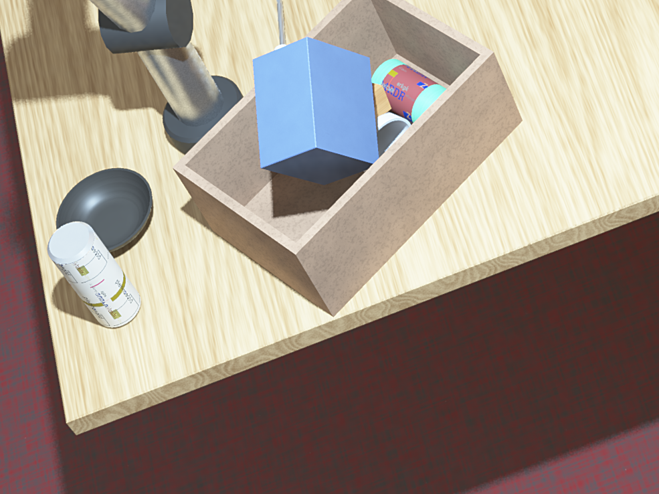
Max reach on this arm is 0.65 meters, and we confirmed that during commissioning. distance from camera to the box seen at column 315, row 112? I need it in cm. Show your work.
True size ≈ 12.2 cm
Edge pixels: (257, 115), (373, 106)
Apparent size = sqrt((373 - 257)^2 + (115 - 106)^2) = 116 px
Focal length ≈ 2240 px
Distance = focal length * true size / apparent size = 2240 * 12.2 / 116 = 235.6 cm
